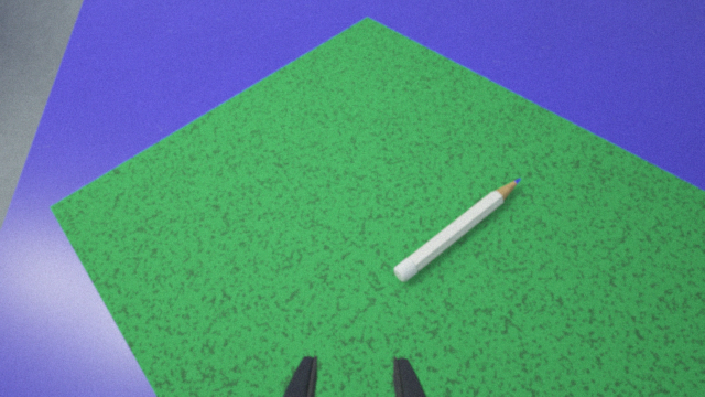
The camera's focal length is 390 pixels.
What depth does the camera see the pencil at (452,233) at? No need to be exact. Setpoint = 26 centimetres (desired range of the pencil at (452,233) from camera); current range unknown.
25 centimetres.

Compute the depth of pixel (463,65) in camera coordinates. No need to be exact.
37 centimetres.

